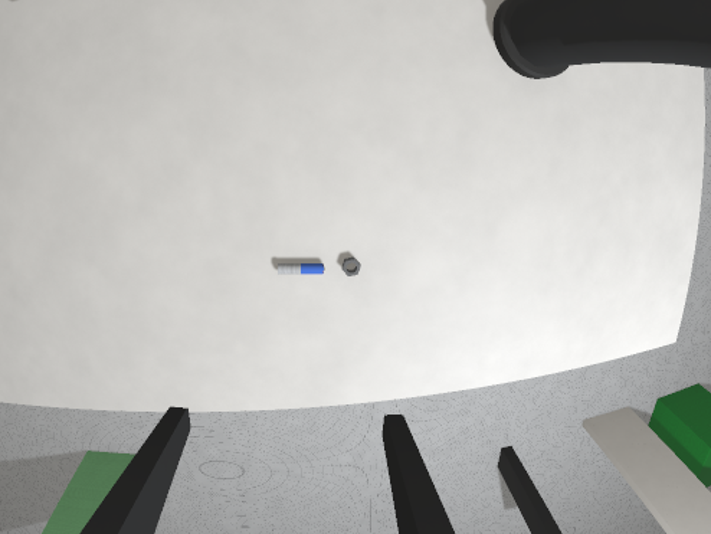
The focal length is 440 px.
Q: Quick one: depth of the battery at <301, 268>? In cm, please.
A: 41.6
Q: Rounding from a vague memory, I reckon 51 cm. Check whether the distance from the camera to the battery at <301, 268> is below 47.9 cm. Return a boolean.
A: true
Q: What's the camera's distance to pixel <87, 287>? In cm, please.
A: 40.7
